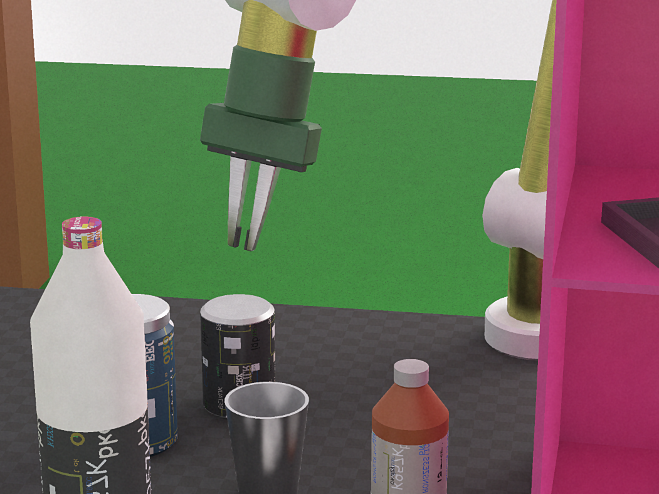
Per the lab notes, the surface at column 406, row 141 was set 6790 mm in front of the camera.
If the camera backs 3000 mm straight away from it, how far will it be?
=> 9790 mm
